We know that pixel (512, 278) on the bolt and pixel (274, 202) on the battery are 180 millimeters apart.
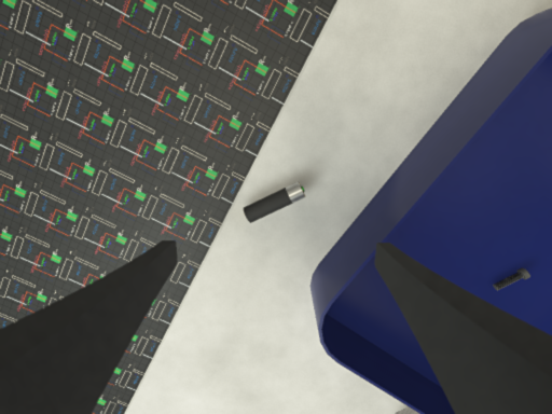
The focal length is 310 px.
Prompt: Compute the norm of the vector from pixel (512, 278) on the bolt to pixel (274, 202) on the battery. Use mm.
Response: Measured in 3D, the distance from pixel (512, 278) on the bolt to pixel (274, 202) on the battery is 180 millimeters.

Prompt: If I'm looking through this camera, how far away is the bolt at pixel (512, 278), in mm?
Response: The scene depth at the bolt at pixel (512, 278) is 222 millimeters.

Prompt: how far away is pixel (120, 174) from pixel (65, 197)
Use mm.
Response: The segment joining pixel (65, 197) and pixel (120, 174) has a length of 171 millimeters.

